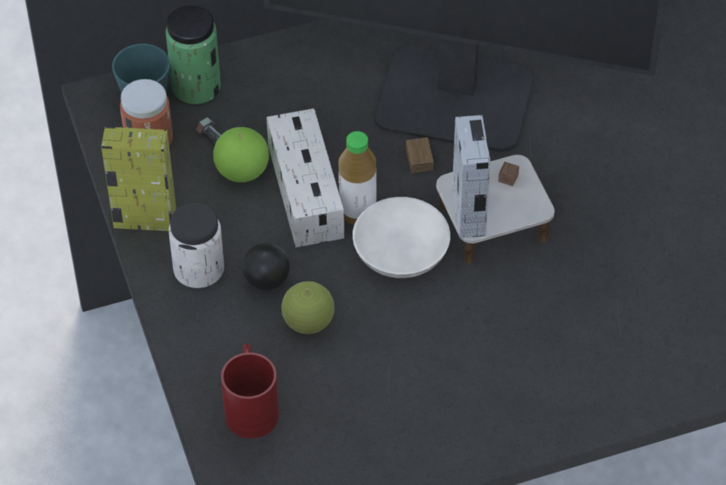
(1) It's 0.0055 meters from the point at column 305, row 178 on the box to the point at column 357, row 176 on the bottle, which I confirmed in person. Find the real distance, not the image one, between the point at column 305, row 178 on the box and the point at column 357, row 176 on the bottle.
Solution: I think there's been a mix-up: it looks like 0.09 meters, not 0.0055 meters.
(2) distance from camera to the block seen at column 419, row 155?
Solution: About 3.26 meters.
